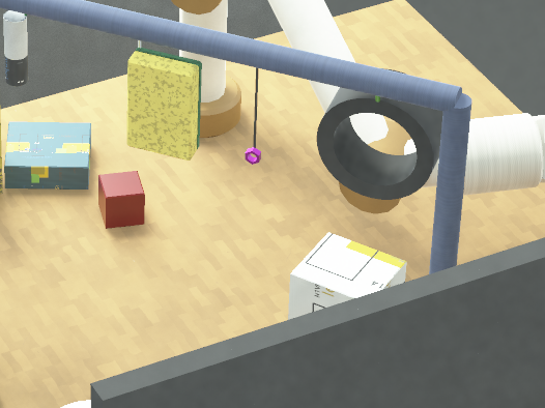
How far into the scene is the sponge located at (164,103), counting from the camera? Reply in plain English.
The camera is 2.41 metres from the sponge located at (164,103).

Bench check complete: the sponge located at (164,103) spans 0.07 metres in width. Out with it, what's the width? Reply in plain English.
0.07 metres wide.

